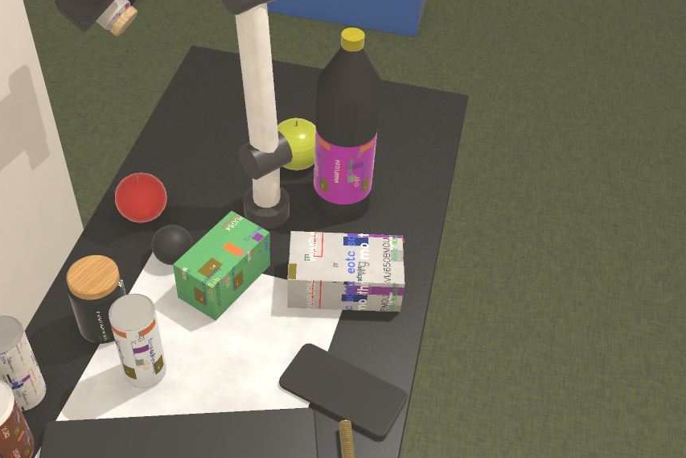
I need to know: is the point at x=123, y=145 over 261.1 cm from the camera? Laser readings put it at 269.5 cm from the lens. yep
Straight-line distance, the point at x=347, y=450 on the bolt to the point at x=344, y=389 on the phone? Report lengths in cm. It comes to 9.4 cm.
